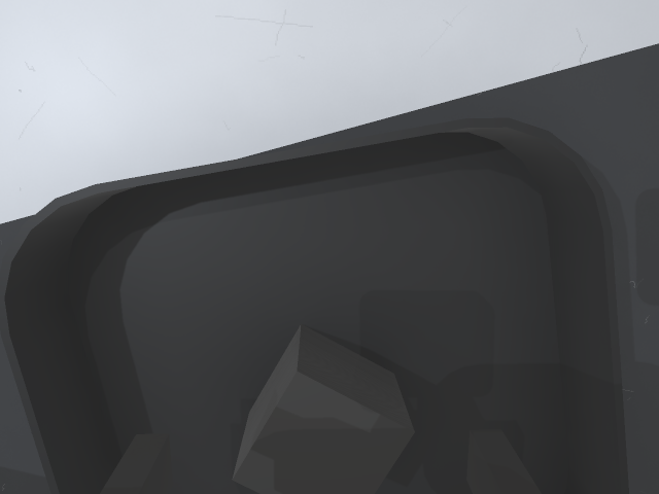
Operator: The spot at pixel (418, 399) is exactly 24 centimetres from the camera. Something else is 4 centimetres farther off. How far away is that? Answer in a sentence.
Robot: That comes to 28 centimetres.
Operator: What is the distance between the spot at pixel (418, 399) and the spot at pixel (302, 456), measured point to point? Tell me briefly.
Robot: Straight line: 7.4 centimetres.
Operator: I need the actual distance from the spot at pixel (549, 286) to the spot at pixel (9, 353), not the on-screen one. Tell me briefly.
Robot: 22.5 centimetres
